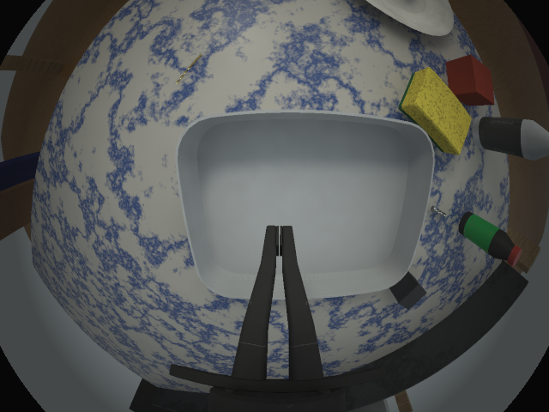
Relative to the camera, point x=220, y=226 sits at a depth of 9.4 inches.
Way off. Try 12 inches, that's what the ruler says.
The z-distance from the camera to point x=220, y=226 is 12 inches.
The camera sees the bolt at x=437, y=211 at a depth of 11.1 inches.
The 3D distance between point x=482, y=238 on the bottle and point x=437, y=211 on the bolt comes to 5.3 inches.
